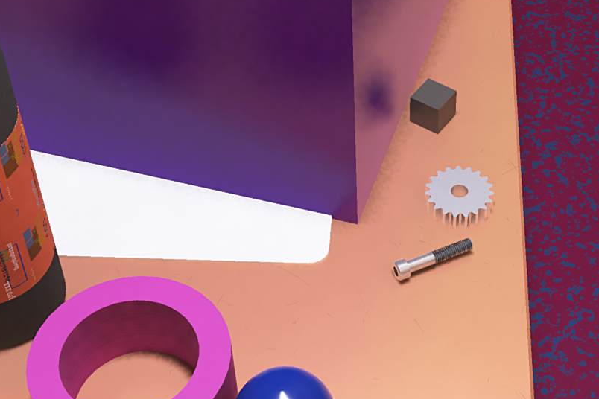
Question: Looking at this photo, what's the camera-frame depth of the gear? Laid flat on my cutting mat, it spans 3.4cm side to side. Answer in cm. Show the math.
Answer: Actual size ~ 3.4 cm (your figure)
Edges: (425, 196), (493, 196)
Size in the image = 493 - 425 = 68 px
Focal length ~ 1340 px
Depth = focal length * actual size / size in the image = 1340 * 3.4 / 68 = 67.0 cm
